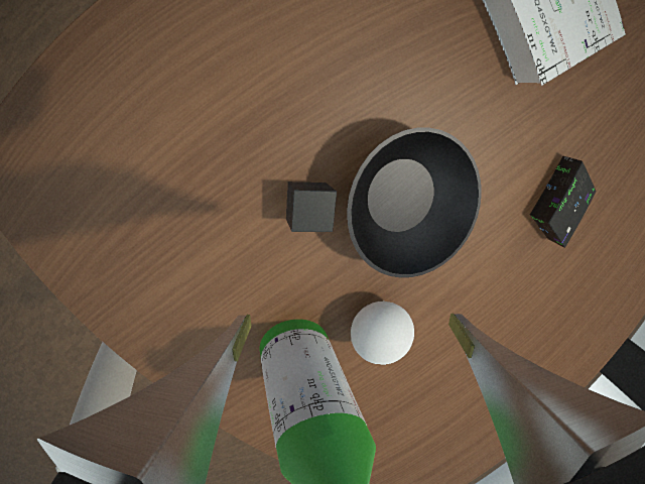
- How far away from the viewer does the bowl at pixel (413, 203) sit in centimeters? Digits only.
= 26.4
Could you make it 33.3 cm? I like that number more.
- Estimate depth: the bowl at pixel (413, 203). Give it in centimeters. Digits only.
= 26.4
